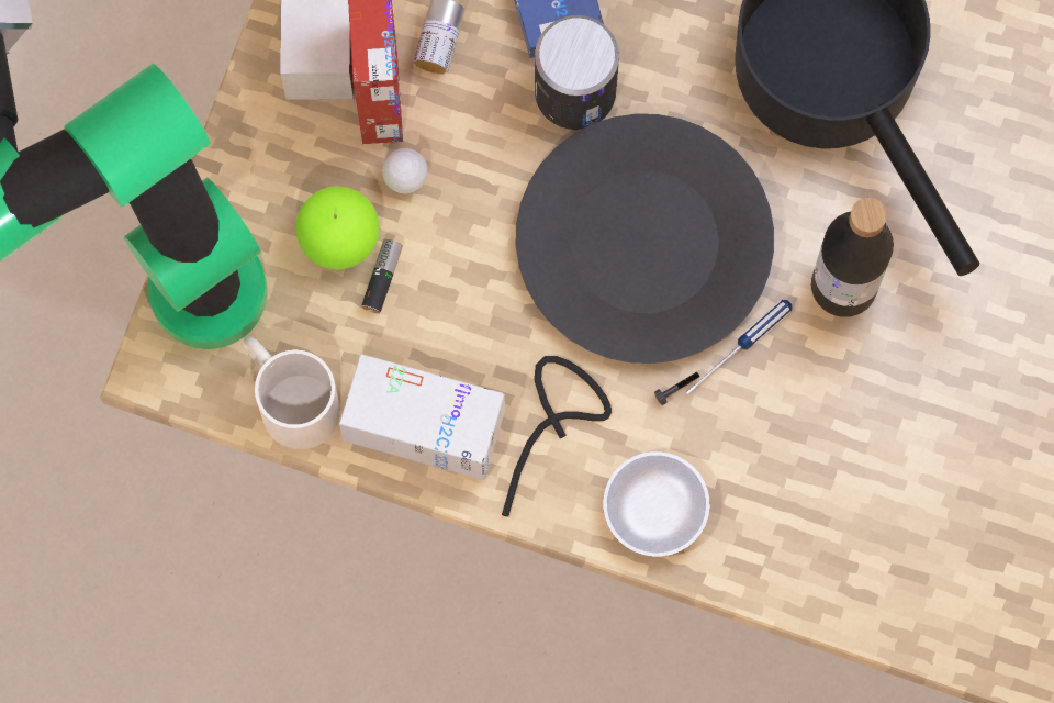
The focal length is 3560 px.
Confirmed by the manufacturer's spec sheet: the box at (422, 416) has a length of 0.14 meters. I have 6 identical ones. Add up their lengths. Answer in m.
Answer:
0.84
